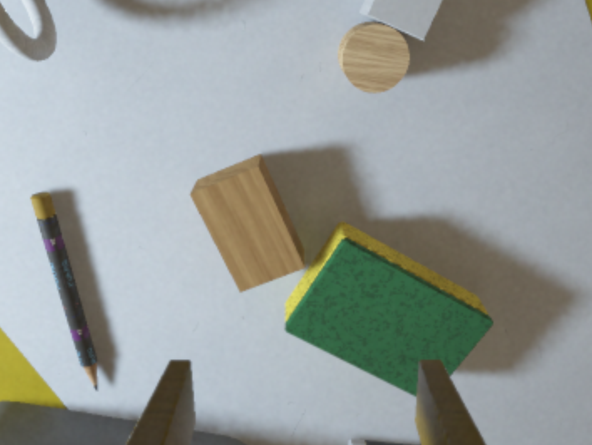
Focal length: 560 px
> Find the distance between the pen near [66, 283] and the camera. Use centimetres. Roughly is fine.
Around 34 cm.
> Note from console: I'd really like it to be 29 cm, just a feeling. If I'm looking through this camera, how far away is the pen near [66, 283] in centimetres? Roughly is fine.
The pen near [66, 283] sits about 34 cm away.
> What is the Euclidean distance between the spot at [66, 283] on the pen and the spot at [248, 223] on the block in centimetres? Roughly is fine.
About 12 cm.
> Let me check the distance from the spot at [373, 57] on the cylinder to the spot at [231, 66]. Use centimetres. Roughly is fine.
~8 cm
